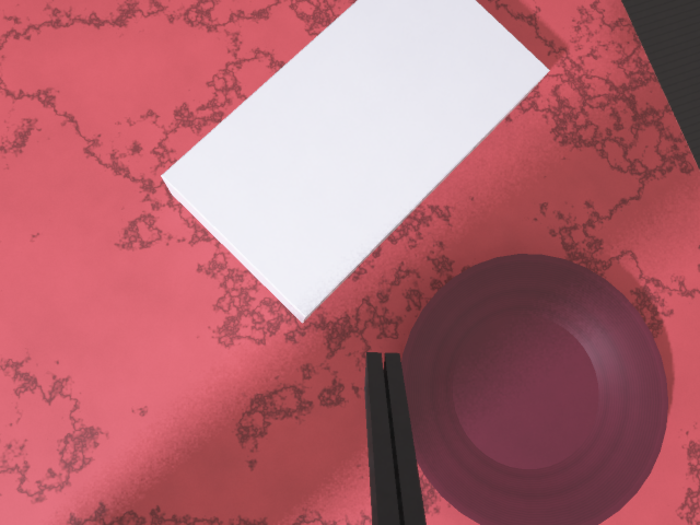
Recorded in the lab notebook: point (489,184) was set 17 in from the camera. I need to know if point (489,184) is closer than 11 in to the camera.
No
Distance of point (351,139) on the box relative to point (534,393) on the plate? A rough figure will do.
8 in
